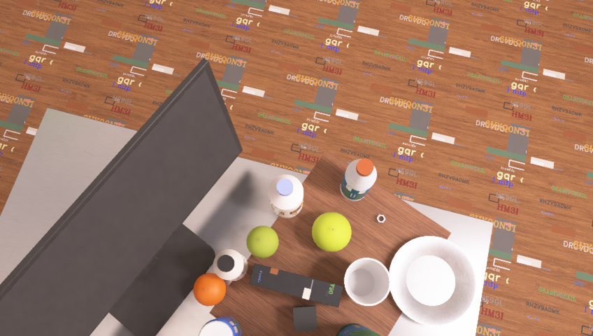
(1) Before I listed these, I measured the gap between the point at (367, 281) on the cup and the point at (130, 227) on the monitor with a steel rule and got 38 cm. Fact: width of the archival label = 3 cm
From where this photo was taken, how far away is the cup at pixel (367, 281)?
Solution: roughly 73 cm
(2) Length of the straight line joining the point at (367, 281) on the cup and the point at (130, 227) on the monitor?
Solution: 38 cm
